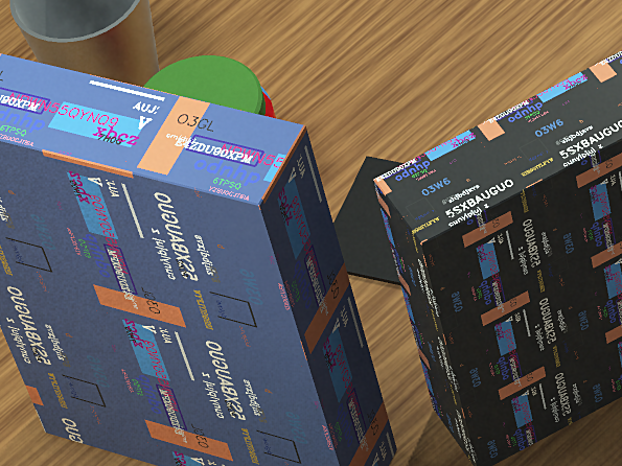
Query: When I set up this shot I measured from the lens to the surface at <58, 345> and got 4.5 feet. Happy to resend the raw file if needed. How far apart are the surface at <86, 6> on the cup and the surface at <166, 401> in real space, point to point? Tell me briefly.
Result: It comes to 0.8 feet.
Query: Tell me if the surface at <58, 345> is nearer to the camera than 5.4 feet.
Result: Yes.
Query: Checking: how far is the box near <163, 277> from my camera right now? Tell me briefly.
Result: The depth is 4.2 feet.
